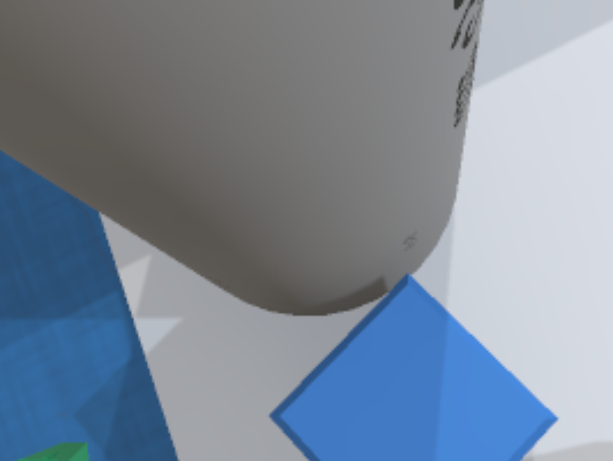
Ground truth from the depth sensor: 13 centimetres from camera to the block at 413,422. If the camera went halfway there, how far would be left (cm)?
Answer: 6.5 centimetres
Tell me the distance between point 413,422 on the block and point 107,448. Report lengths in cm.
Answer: about 6.5 centimetres
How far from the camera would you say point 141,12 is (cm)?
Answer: about 4 centimetres
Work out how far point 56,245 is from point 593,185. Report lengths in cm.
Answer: about 10.4 centimetres
